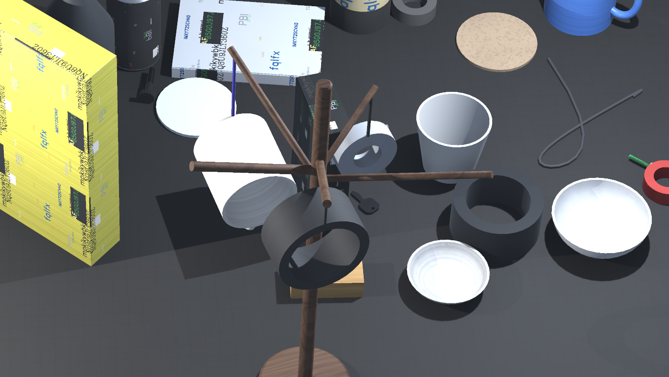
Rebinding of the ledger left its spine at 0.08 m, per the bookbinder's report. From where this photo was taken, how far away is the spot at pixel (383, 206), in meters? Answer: 3.12 m
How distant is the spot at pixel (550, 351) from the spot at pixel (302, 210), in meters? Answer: 0.5 m
